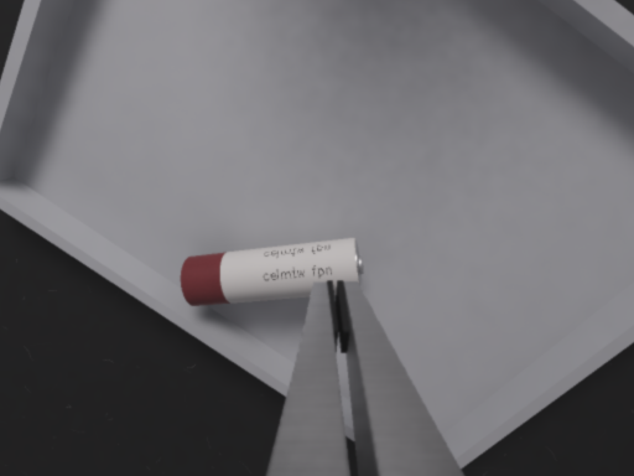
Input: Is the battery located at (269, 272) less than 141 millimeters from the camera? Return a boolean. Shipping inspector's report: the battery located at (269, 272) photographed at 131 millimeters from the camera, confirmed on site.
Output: True.
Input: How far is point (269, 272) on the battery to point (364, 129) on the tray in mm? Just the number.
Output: 56
